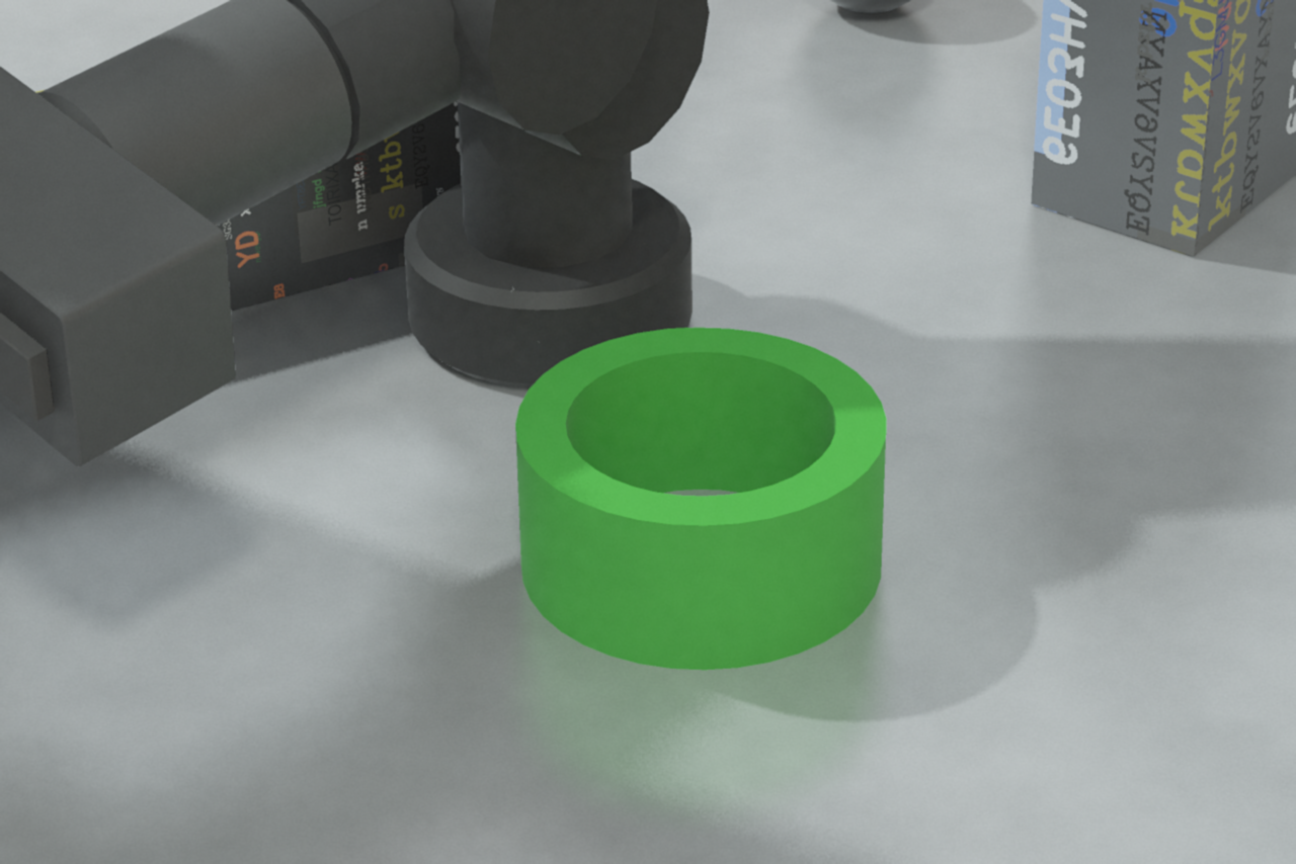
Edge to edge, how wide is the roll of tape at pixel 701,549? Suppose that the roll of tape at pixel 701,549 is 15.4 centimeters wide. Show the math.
Real span = 15.4 cm (given)
No estimate is needed, so the answer is 15.4 cm.
